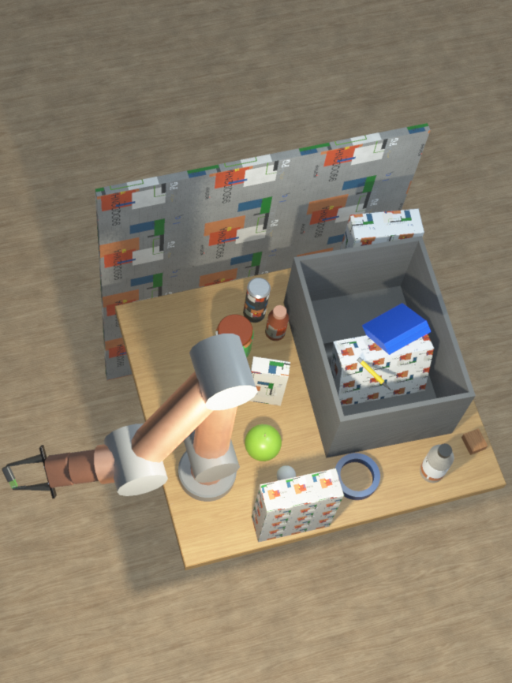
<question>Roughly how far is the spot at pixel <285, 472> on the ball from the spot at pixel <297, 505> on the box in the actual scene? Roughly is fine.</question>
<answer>22 cm.</answer>
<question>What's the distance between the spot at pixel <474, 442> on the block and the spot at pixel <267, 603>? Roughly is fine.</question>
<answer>82 cm.</answer>
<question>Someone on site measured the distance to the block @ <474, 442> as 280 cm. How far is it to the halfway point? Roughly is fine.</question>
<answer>140 cm.</answer>
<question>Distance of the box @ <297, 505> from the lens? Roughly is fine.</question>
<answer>250 cm.</answer>
